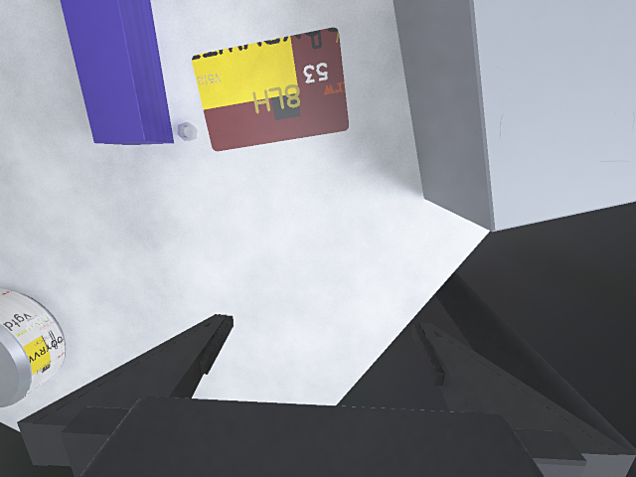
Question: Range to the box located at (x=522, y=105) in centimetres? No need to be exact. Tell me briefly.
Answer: 9 cm, roughly.

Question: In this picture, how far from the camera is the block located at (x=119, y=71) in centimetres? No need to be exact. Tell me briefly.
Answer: It's roughly 14 cm from the lens.

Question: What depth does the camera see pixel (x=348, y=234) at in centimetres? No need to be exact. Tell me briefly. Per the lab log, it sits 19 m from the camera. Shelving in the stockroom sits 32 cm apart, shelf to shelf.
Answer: That 19 m doesn't fit this picture. I'd estimate 19 cm.

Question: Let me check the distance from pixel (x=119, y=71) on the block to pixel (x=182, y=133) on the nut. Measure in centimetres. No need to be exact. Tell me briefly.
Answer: Roughly 4 cm.

